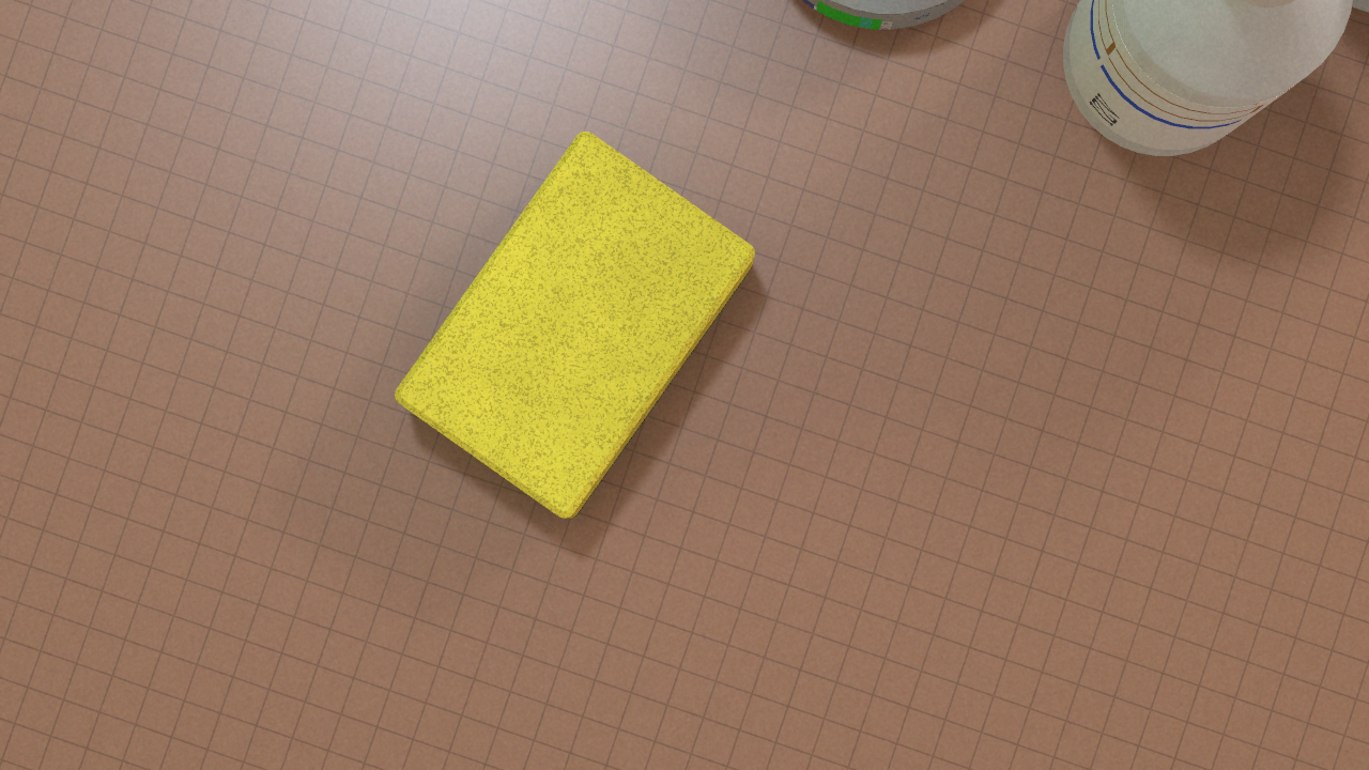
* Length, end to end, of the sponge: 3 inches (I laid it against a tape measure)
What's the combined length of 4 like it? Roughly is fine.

12 inches

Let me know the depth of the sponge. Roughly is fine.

24 inches

